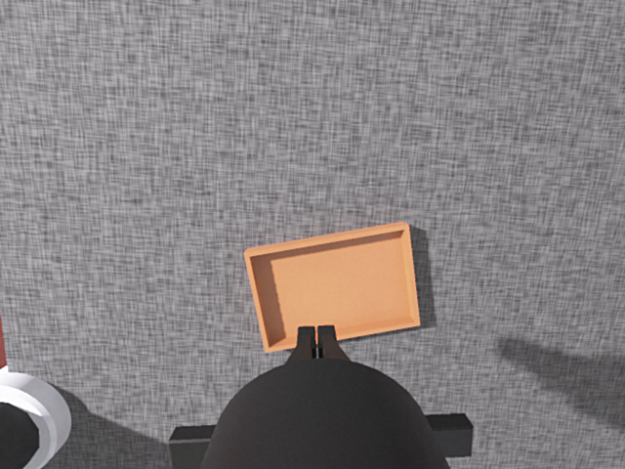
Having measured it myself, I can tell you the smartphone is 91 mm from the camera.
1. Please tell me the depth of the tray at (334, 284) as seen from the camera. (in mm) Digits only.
268
